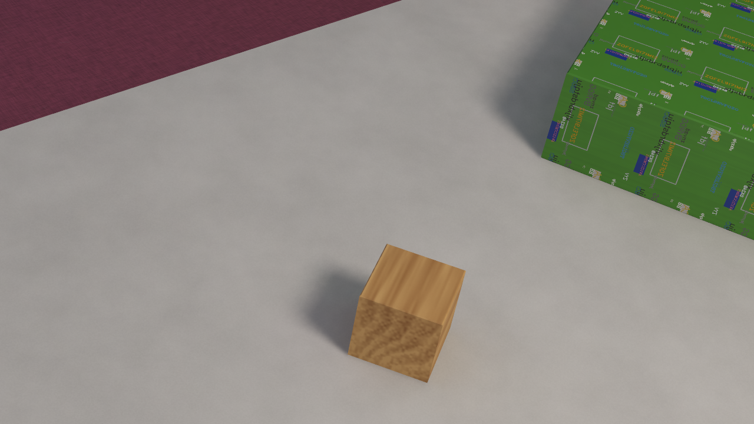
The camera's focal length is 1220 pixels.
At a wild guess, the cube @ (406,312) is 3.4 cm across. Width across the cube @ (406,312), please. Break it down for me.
Distance ≈ 54.3 cm
Endpoints: (360, 296), (449, 328)
Span in the image = sqrt((449 - 360)^2 + (328 - 296)^2) = 95 px
Physical span = distance * span in the image / focal length = 54.3 * 95 / 1220 = 4.2 cm
